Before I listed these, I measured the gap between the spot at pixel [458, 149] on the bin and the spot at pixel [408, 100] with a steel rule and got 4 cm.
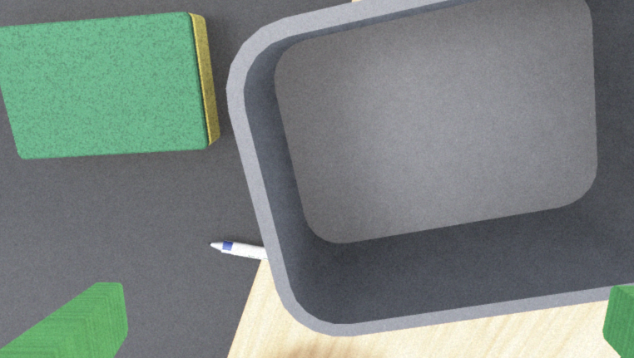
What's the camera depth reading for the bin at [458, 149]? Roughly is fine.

The camera is 24 cm from the bin at [458, 149].

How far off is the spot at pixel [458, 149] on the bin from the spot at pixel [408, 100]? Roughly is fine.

I'll go with the given 4 cm.

